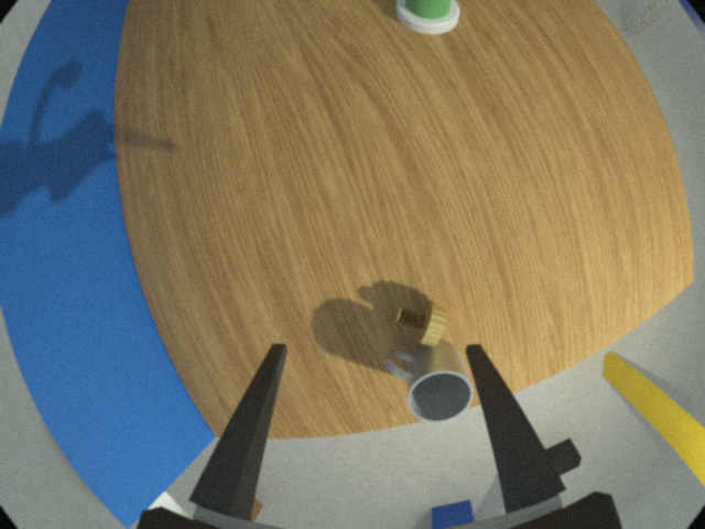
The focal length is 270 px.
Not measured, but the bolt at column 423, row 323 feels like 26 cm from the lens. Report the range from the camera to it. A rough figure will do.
29 cm.
